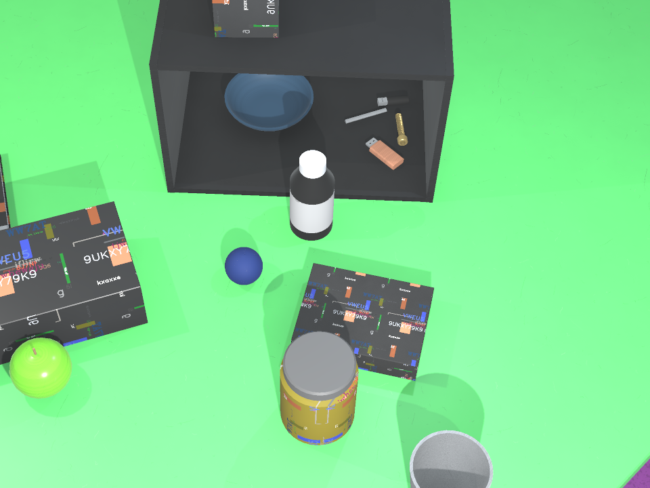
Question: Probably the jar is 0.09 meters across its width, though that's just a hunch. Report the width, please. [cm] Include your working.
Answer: Depth ≈ 107.1 cm
Edges: (280, 388), (357, 388)
Apparent span = 357 - 280 = 77 px
Focal length ≈ 1100 px
Real span = depth × apparent span / focal length = 107.1 × 77 / 1100 = 7.5 cm
